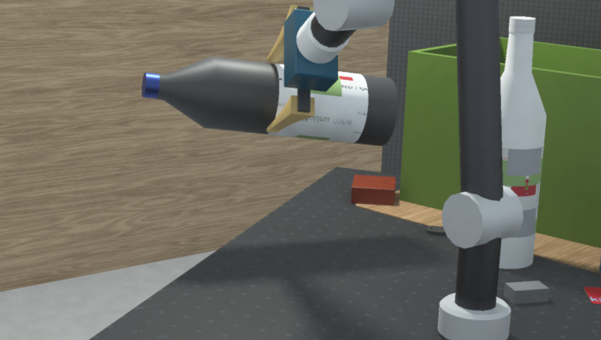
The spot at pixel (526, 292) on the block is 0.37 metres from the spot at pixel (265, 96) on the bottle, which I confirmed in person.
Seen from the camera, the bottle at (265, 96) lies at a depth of 1.273 metres.
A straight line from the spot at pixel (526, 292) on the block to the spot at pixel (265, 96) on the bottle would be 0.37 metres long.
